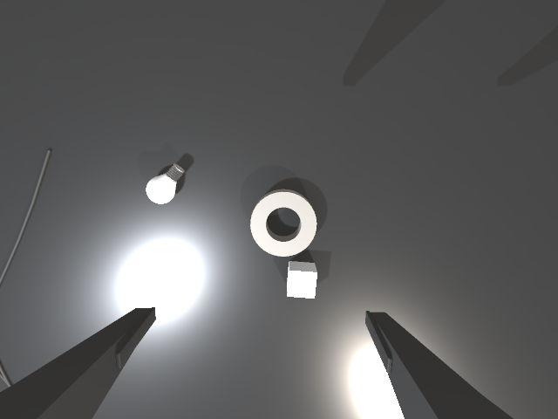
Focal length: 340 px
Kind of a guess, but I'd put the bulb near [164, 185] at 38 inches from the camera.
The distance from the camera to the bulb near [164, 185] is 11.7 inches.
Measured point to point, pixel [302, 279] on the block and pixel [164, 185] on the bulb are 5.9 inches apart.
